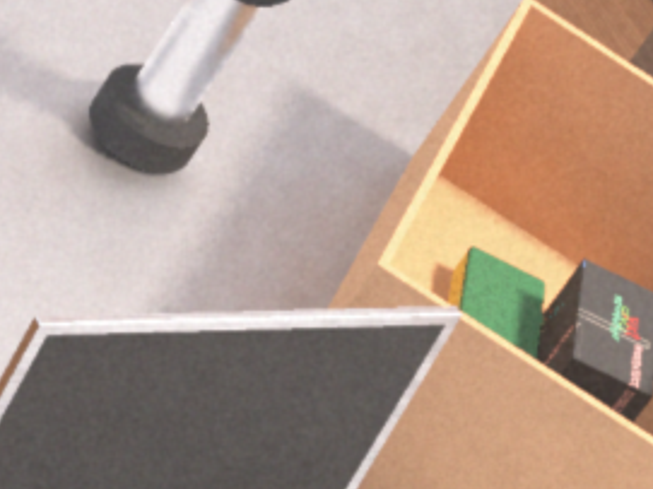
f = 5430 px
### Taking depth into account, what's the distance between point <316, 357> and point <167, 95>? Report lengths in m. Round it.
0.4

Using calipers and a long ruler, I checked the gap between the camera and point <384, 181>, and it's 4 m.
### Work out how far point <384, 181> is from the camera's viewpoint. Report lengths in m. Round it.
4

